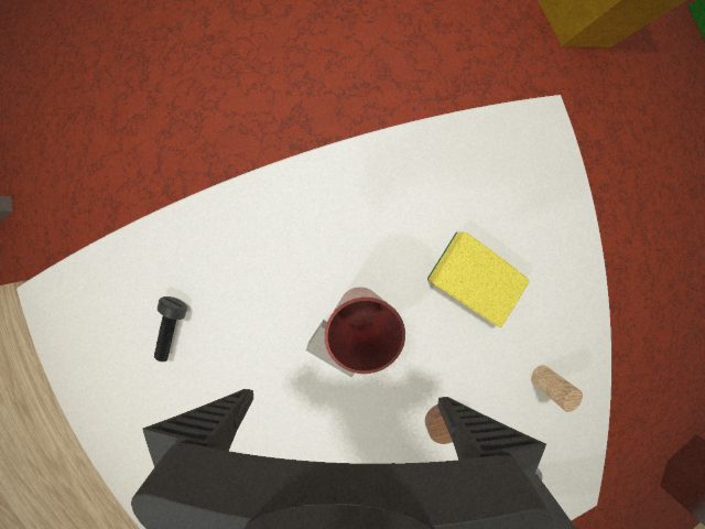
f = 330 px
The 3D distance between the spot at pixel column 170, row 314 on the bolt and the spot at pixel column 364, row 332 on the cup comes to 22.8cm.
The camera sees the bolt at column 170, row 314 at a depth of 34.5cm.
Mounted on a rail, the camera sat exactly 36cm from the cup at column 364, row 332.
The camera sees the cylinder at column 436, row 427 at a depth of 37.2cm.
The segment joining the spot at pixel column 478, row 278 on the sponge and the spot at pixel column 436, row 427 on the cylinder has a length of 19.3cm.
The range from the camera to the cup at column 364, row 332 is 36cm.
